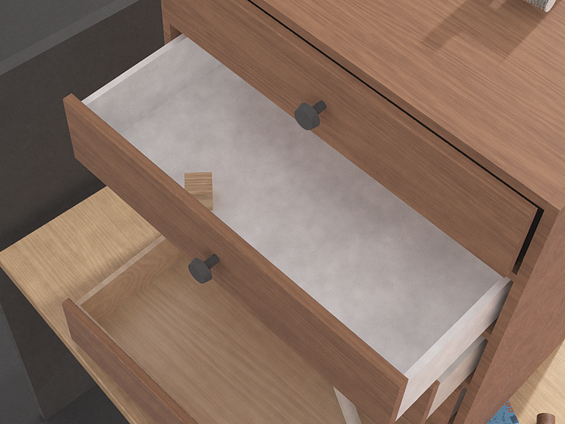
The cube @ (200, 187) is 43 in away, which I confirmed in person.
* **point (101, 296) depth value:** 54.2 in
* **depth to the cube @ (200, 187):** 43 in
